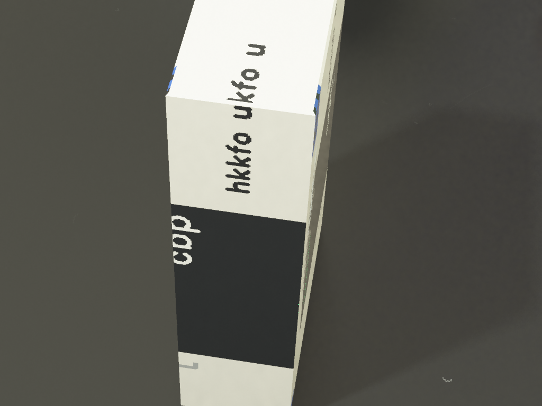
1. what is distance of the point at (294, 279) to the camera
364 millimeters.
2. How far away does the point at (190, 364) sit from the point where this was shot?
410 millimeters.
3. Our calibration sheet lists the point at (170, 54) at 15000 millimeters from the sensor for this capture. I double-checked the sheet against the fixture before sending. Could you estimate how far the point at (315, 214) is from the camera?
407 millimeters.
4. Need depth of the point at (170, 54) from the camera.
I think there's been a mix-up: it looks like 557 millimeters, not 15000 millimeters.
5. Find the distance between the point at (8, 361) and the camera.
443 millimeters.
